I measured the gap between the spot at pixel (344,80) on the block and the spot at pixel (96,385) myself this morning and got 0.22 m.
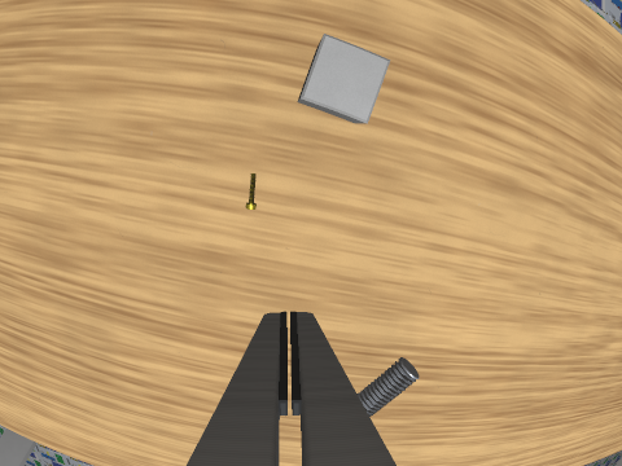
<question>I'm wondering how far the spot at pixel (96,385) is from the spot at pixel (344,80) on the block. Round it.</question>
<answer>It comes to 0.22 m.</answer>
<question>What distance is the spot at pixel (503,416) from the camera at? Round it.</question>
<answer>Depth: 0.22 m.</answer>
